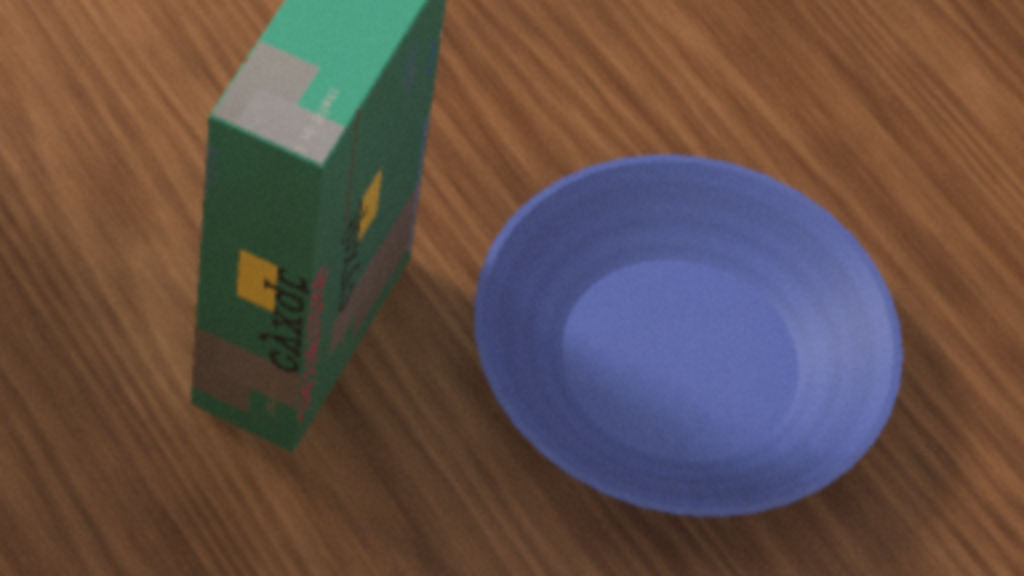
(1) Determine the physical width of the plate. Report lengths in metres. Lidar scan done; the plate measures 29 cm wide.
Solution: 0.29 m
